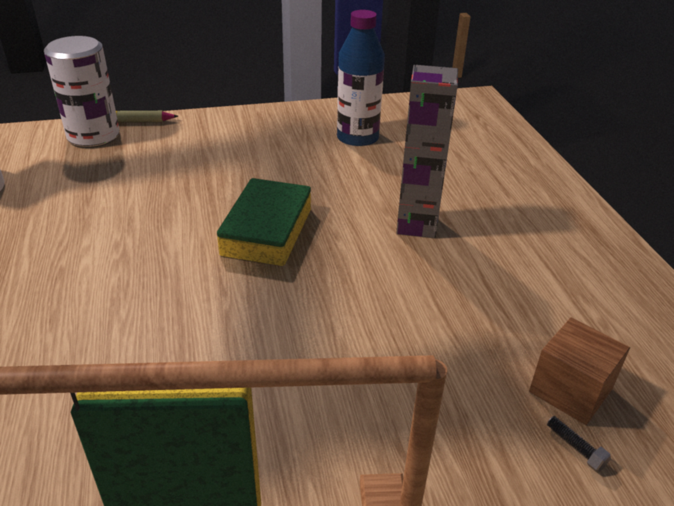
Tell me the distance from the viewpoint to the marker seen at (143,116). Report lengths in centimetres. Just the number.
87.5
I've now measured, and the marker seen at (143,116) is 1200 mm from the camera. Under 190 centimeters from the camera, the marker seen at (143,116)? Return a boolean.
True
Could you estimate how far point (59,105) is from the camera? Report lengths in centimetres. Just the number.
109.5
